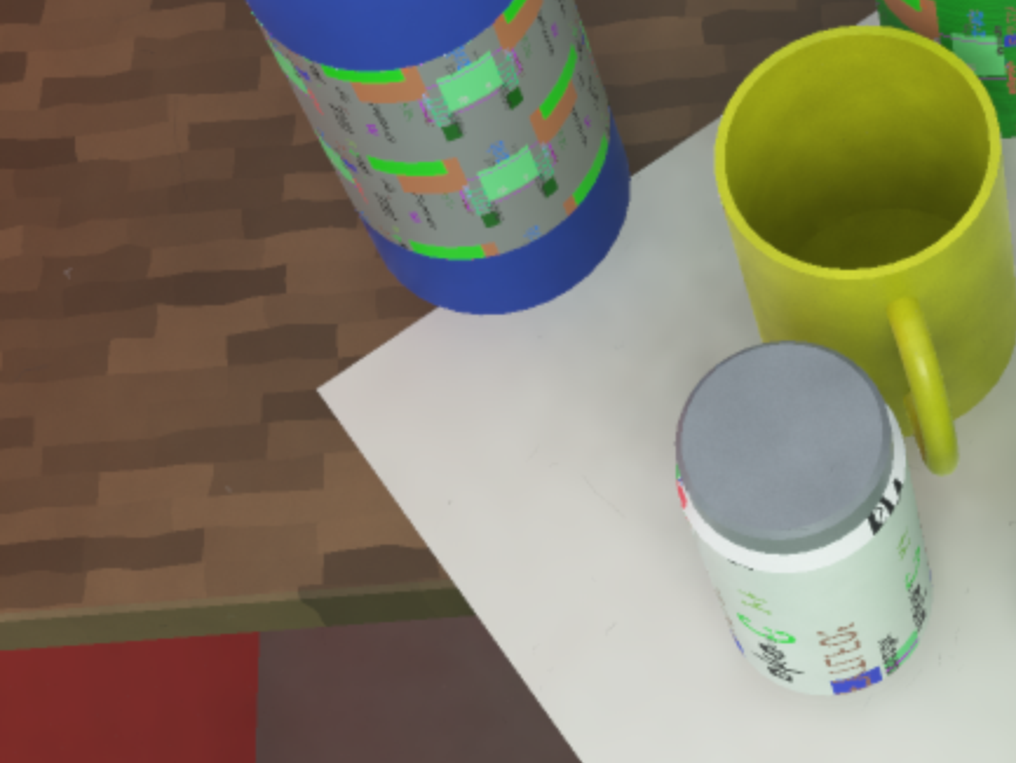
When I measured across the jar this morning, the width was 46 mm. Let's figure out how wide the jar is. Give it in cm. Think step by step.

Physical size ~ 4.6 cm (from the question)
Answer: 4.6 cm
